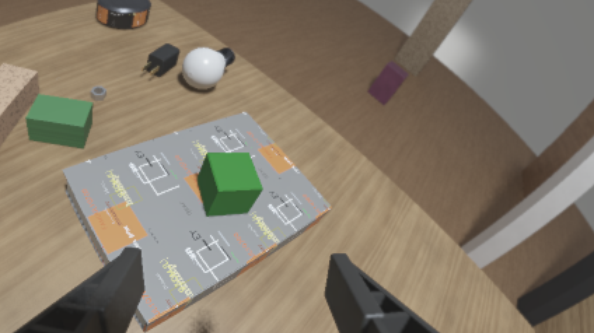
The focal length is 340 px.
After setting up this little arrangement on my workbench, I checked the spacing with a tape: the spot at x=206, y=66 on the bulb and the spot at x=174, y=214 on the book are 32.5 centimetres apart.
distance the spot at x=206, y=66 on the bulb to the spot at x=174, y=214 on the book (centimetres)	32.5
